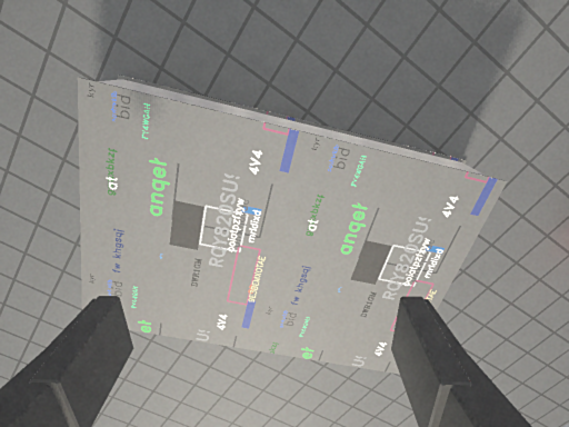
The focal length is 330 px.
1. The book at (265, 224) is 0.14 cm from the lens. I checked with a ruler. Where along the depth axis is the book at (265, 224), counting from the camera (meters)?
About 0.14 meters, going by the photo. Is 0.14 cm a typo?
